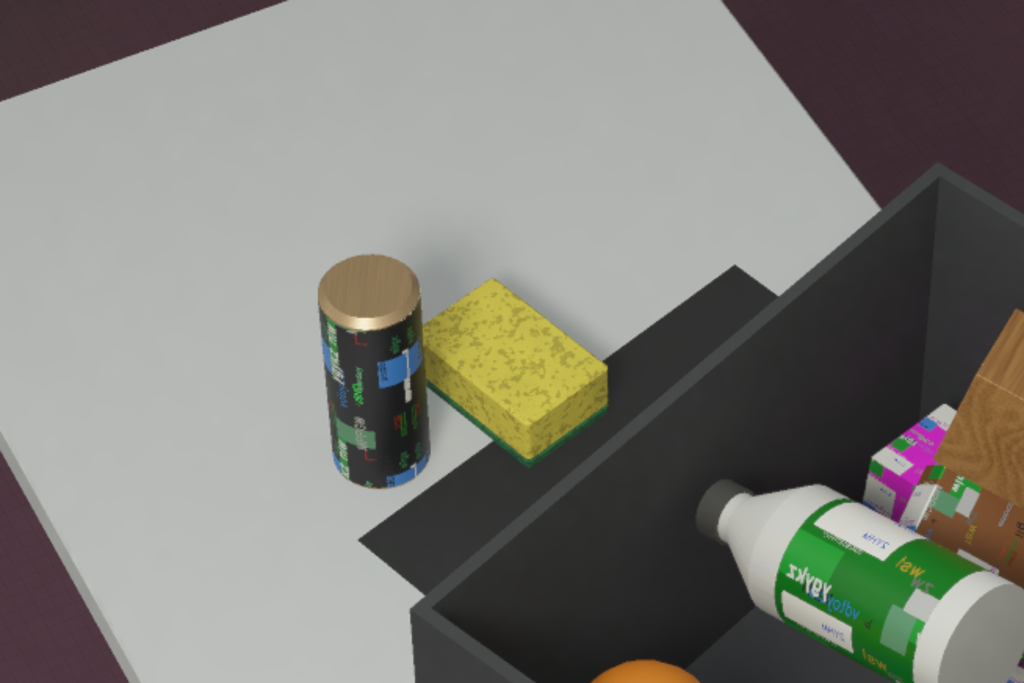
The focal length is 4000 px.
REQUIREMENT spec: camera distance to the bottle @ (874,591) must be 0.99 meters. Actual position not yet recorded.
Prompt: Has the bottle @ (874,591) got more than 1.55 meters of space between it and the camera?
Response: yep

